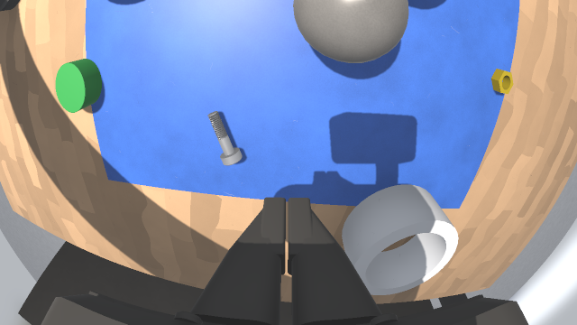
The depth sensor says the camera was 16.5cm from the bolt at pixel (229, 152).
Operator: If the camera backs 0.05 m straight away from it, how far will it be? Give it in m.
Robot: 0.215
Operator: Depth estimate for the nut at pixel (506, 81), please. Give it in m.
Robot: 0.138
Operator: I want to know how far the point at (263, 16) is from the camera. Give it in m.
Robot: 0.132
